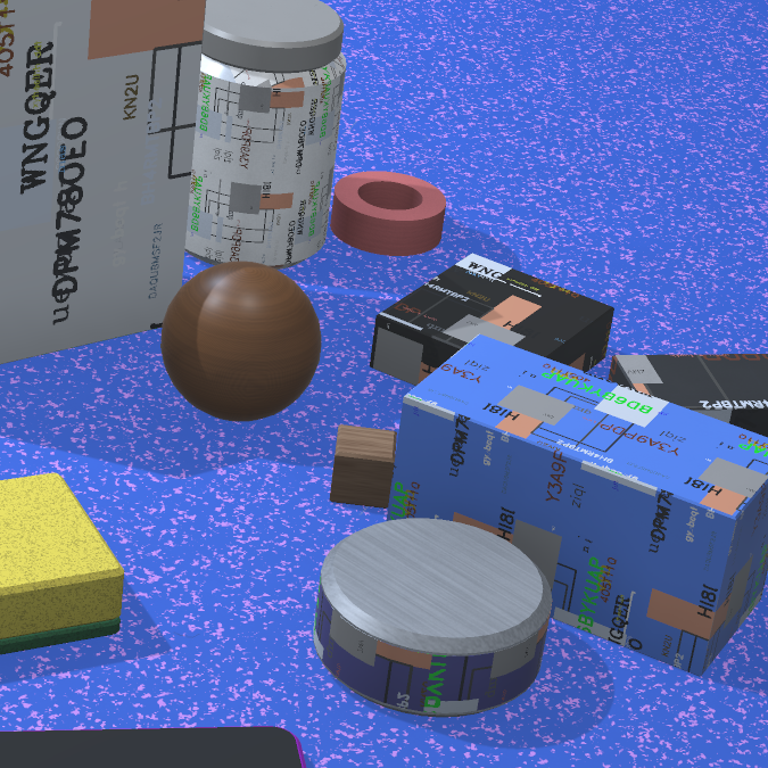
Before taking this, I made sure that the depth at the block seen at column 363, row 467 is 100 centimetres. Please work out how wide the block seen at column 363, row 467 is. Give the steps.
Depth ≈ 100.0 cm (your figure)
Edges: (333, 462), (393, 470)
Apparent span = √((393 - 333)² + (470 - 462)²) = 61 px
Focal length ≈ 2500 px
Physical span = depth × apparent span / focal length = 100.0 × 61 / 2500 = 2.4 cm
